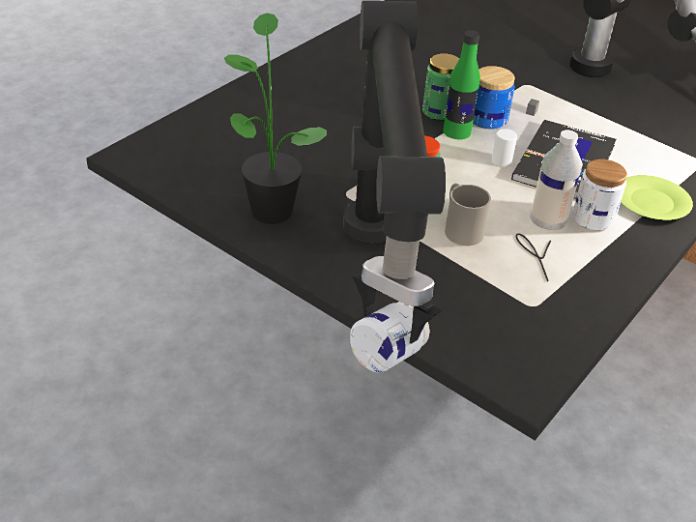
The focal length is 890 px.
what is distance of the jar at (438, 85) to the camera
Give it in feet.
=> 6.2 ft
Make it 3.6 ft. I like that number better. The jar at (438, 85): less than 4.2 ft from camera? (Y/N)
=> N
